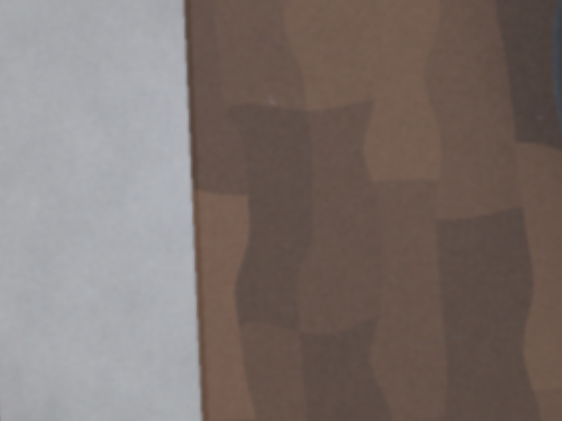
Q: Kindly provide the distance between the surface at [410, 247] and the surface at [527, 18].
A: roughly 58 millimetres
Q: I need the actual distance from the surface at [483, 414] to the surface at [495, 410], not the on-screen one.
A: roughly 3 millimetres
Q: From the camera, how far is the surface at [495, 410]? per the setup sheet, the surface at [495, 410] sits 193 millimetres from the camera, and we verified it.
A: 193 millimetres
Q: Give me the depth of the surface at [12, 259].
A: roughly 1020 millimetres
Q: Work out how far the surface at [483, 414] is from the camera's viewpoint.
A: roughly 193 millimetres
